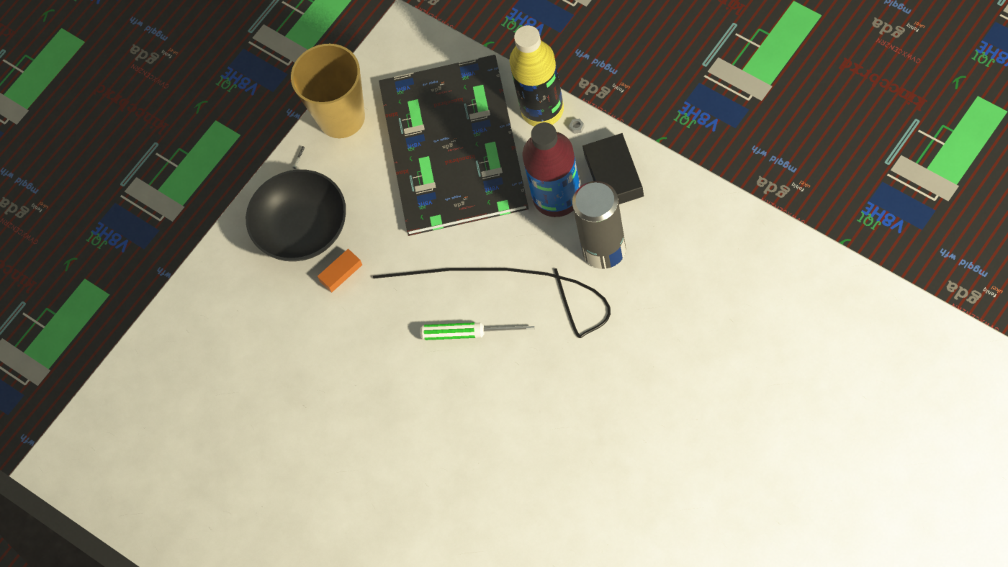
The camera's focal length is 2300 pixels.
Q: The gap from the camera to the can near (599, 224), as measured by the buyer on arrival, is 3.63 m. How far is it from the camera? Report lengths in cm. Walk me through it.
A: Depth = 363.0 cm (your figure)
So the depth is 363.0 cm.
